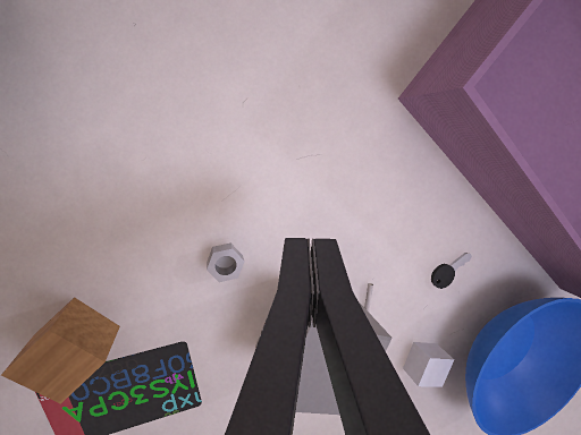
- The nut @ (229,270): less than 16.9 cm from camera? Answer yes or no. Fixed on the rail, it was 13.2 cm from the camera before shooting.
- Yes.
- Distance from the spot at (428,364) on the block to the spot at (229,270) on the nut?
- 12.5 cm.
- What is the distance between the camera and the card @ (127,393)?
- 13.7 cm.
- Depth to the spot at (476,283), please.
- 18.2 cm.
